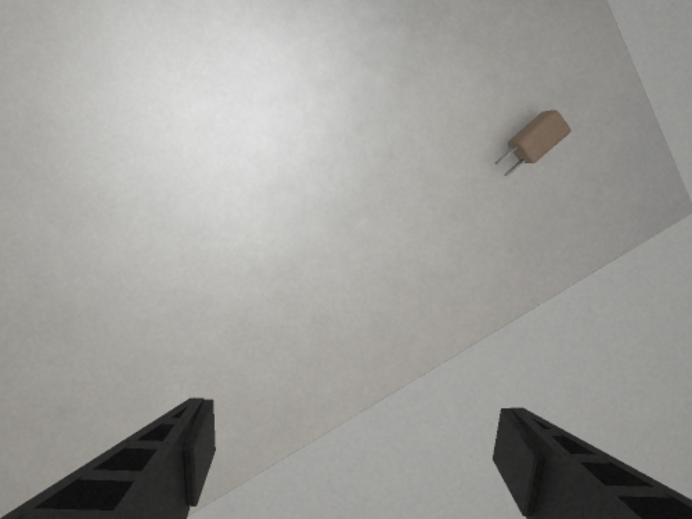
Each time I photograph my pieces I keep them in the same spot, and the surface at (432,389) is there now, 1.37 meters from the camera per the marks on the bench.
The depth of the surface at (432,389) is 1.37 meters.
